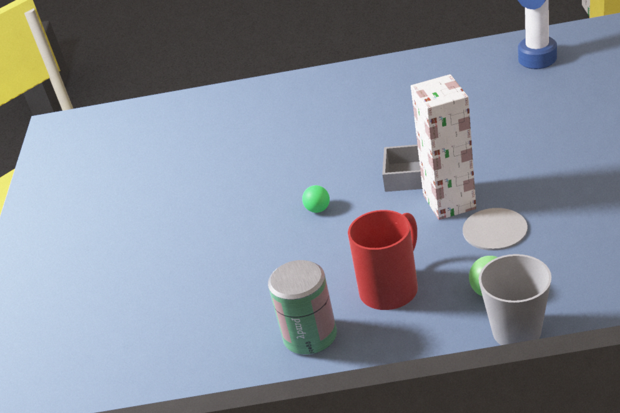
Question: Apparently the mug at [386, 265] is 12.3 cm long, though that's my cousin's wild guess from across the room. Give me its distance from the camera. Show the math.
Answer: Real size: about 13.7 cm
Endpoints: (382, 209), (382, 309)
Size in the image = 309 - 209 = 100 px
Focal length: about 940 px
Depth = focal length * real size / size in the image = 940 * 13.7 / 100 = 128.8 cm
